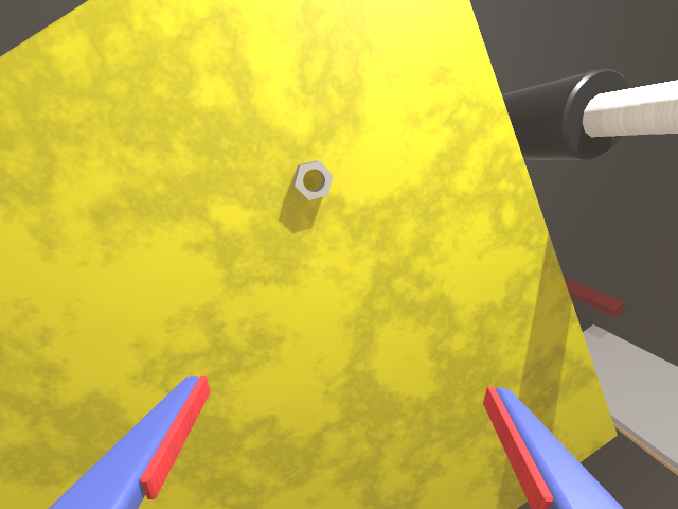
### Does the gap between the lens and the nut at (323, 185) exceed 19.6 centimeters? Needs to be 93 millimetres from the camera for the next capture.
Yes.

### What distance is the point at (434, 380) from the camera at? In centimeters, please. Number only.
41.5

